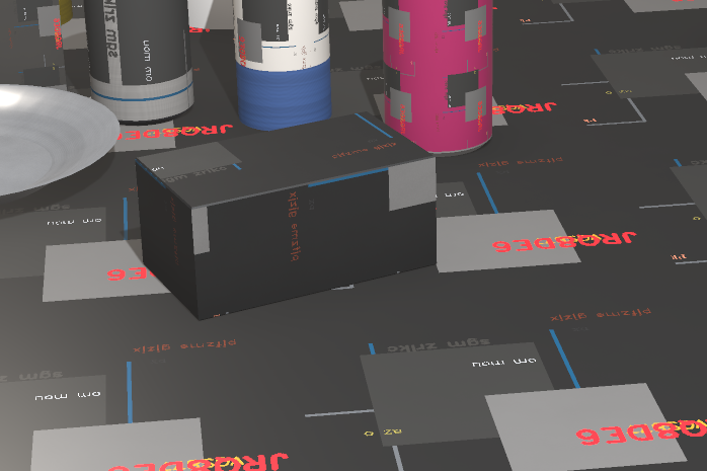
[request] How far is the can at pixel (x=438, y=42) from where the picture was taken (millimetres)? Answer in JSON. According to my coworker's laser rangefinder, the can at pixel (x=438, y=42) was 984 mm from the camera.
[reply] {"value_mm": 984}
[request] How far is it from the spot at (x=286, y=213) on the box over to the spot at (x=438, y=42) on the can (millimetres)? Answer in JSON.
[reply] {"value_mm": 178}
